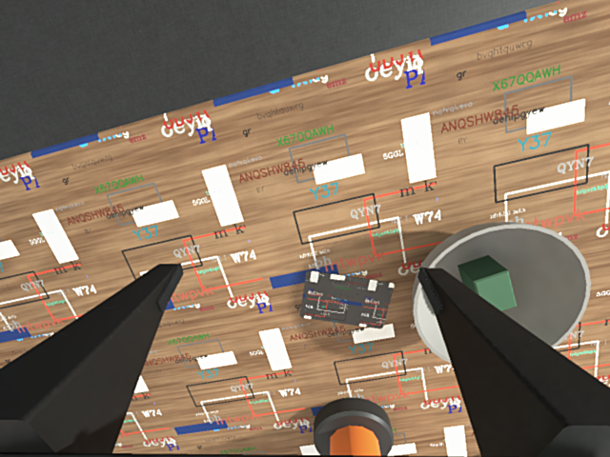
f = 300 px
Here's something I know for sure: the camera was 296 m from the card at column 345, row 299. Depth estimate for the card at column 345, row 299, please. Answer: 296 m can't be right. It looks like about 296 mm.
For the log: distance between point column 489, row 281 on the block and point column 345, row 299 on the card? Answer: Just about 125 mm.
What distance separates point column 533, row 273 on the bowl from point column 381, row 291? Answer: Roughly 130 mm.
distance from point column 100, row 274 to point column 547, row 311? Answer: It comes to 416 mm.
